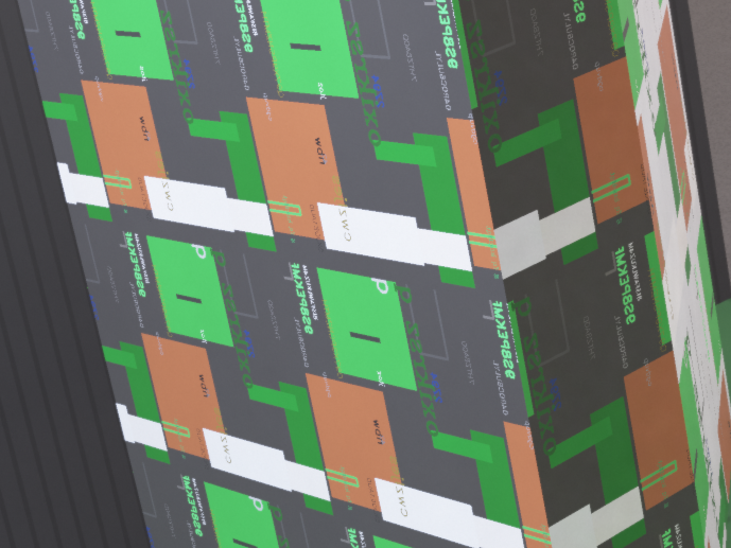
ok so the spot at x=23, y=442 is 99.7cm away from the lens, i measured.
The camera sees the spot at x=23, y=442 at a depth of 99.7cm.
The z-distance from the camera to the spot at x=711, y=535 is 68.5cm.
